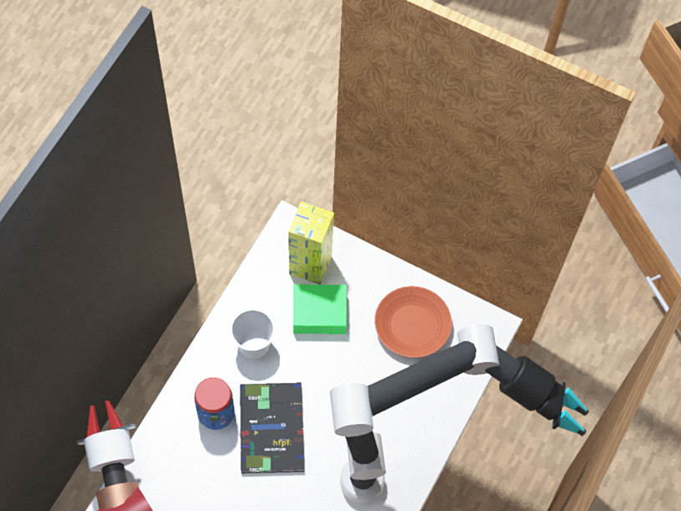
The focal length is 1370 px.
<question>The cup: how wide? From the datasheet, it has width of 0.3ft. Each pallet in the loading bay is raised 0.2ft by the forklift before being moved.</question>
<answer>0.3ft</answer>
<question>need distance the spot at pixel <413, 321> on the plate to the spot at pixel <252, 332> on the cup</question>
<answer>1.1ft</answer>
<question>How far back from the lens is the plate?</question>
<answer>9.6ft</answer>
